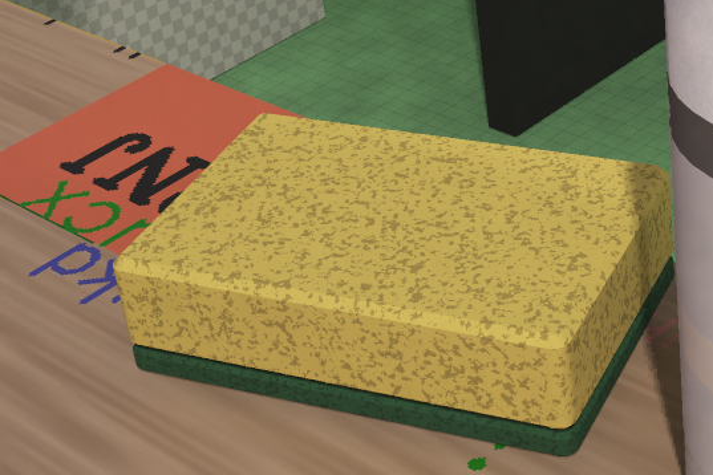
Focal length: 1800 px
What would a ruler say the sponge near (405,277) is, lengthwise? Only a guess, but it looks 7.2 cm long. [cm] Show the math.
Distance ≈ 38.3 cm
Edge pixels: (129, 246), (651, 316)
Size in the image = sqrt((651 - 129)^2 + (316 - 246)^2) = 527 px
Actual size = distance * size in the image / focal length = 38.3 * 527 / 1800 = 11.2 cm
